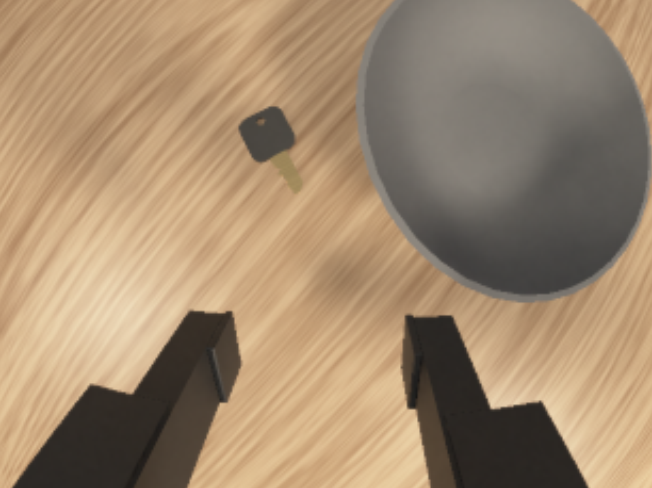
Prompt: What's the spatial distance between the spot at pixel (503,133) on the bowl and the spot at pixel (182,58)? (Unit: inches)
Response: 6.7 inches.

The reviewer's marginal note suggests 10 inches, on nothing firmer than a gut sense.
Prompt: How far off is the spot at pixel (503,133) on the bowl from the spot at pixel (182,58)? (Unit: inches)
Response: 6.7 inches.

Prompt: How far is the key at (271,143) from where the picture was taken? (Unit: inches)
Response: 6.7 inches.

